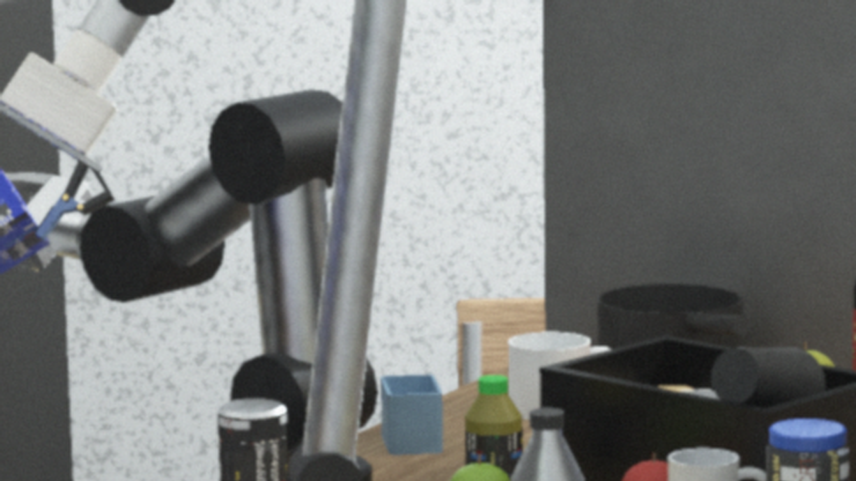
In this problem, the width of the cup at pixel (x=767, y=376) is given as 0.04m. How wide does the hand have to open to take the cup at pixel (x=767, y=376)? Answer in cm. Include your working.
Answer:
True size = 4.0 cm (from the question)
Answer: 4.0 cm
